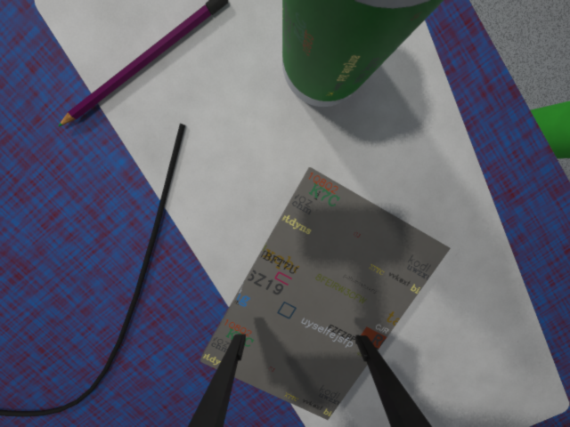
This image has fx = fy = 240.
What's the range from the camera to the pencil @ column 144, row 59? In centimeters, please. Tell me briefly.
Roughly 16.2cm.
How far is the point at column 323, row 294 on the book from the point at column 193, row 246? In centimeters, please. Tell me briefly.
Approximately 10.9cm.
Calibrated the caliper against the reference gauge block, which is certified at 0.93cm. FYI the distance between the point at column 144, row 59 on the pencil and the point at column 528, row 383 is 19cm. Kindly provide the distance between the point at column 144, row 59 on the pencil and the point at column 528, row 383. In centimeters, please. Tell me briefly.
I get 19cm.
